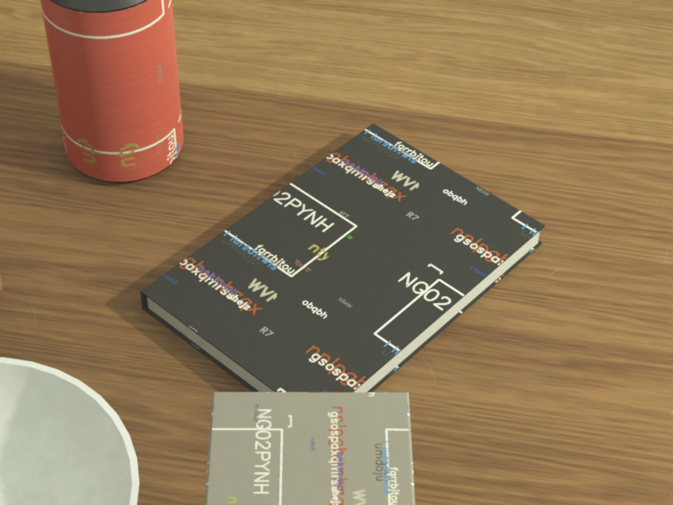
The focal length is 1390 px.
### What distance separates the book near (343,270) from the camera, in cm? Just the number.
70

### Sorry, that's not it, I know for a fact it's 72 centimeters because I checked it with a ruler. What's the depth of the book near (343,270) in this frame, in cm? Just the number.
72

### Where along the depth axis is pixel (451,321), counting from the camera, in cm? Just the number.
71

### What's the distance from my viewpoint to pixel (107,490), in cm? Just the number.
61

